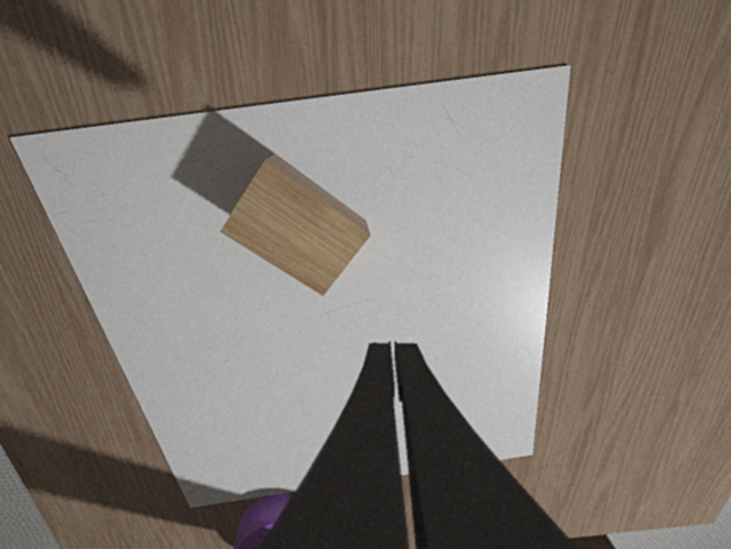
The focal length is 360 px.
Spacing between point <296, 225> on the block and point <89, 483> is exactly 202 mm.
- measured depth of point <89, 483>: 201 mm
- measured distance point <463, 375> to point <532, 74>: 141 mm
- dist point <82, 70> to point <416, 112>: 120 mm
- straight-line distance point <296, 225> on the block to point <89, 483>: 202 mm
